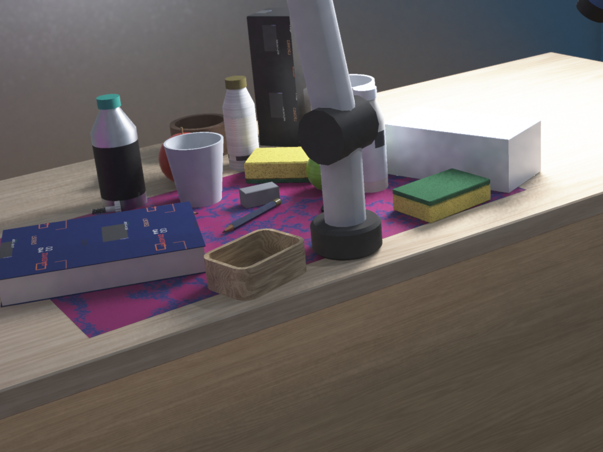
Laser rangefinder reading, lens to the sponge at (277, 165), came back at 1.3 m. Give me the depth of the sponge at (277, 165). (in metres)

1.3 m

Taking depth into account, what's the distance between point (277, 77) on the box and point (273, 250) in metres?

0.43 m

